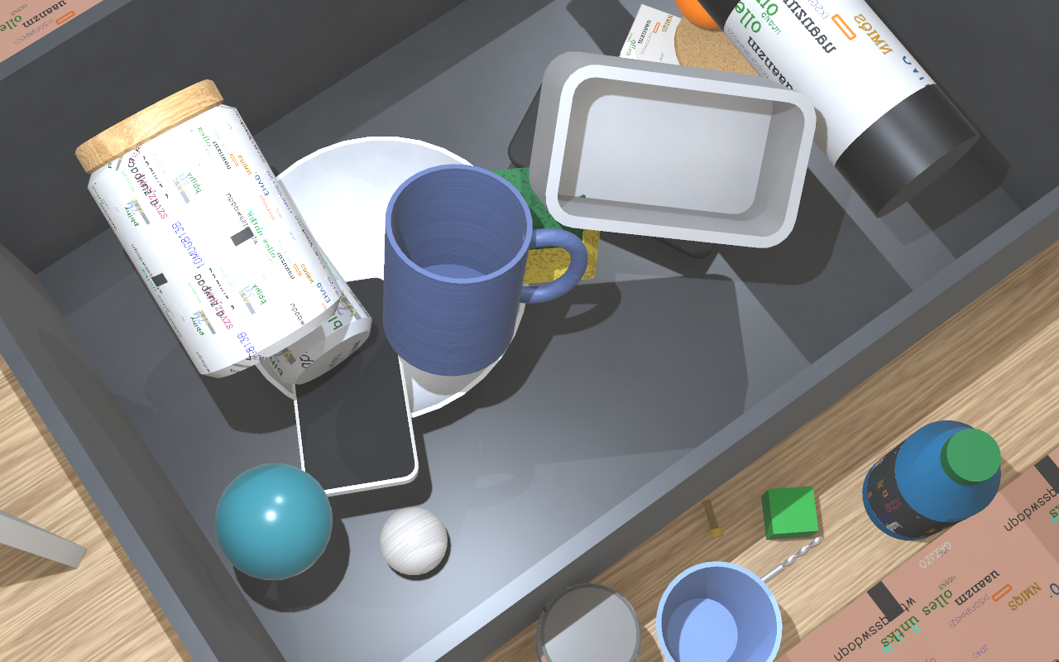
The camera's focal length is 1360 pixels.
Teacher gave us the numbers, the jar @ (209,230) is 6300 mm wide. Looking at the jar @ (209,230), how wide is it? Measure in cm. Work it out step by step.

6300 mm can't be right, so I'll go by the picture.
Distance ≈ 71.2 cm
Edge pixels: (138, 271), (281, 189)
Size in pixels = √((281 − 138)² + (271 − 189)²) = 165 px
Actual size = distance × size in pixels / focal length = 71.2 × 165 / 1360 = 8.6 cm
